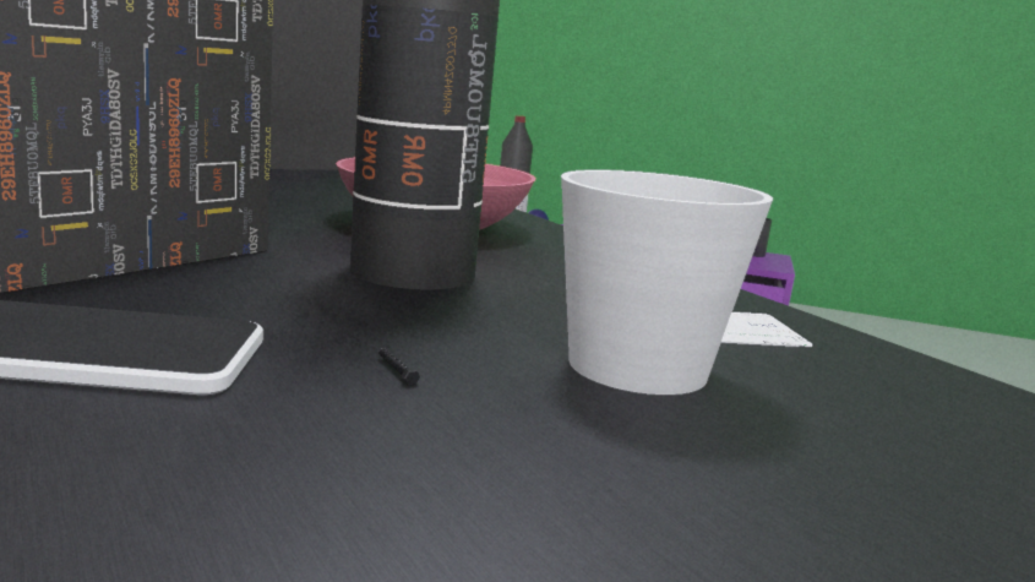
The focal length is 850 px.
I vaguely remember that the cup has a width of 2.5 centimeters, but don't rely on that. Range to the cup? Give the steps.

True size ≈ 6.9 cm
Endpoints: (566, 275), (738, 292)
Size in pixels = sqrt((738 - 566)^2 + (292 - 275)^2) = 173 px
Distance = focal length * true size / size in pixels = 850 * 6.9 / 173 = 33.9 cm
